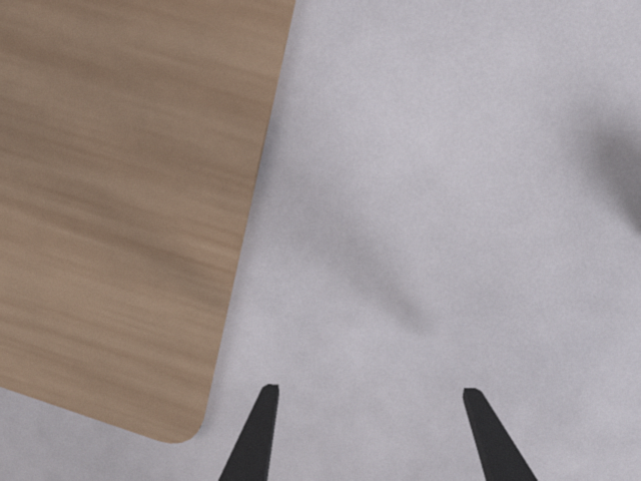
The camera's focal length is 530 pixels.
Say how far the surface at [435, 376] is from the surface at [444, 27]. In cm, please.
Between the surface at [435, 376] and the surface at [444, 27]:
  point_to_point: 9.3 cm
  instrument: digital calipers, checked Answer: 9.3 cm
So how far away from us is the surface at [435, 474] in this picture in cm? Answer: Approx. 16.1 cm
